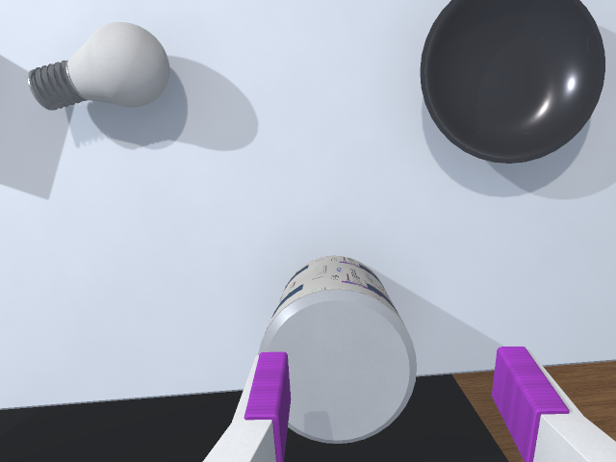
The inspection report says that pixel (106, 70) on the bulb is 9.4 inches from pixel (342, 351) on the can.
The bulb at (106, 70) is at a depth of 12 inches.
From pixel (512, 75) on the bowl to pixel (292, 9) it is 7 inches.
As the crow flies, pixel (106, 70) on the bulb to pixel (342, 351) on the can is 9.4 inches.
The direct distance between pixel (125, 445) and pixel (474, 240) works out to 34.6 inches.
